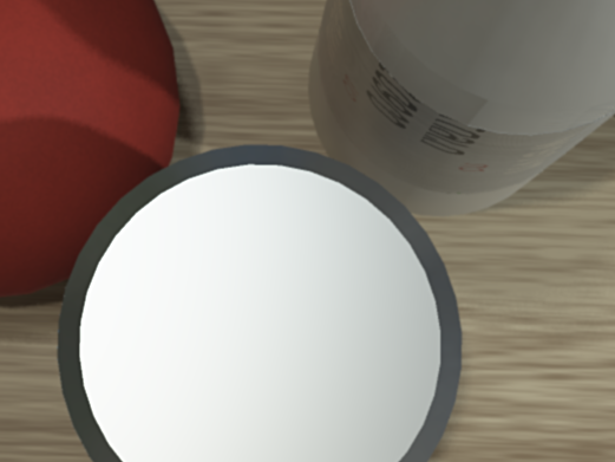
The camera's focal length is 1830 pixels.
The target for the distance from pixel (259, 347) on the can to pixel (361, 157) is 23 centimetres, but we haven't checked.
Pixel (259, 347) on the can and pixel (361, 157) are 10.1 centimetres apart.
